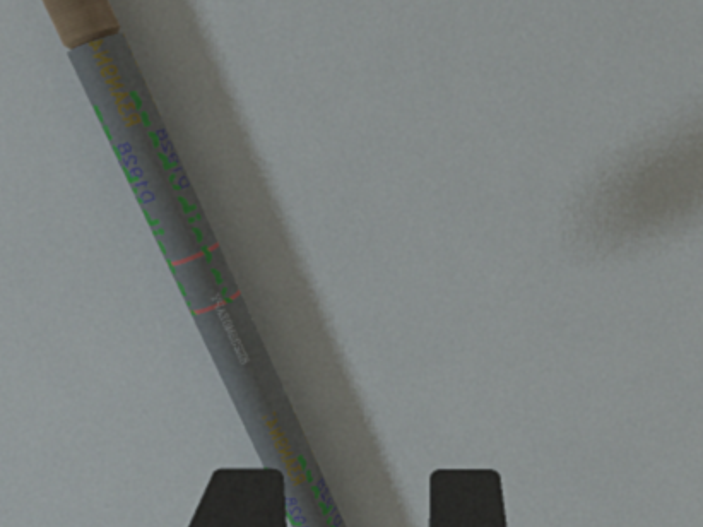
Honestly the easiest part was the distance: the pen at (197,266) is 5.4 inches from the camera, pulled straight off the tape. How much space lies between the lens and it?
The depth of the pen at (197,266) is 5.4 inches.
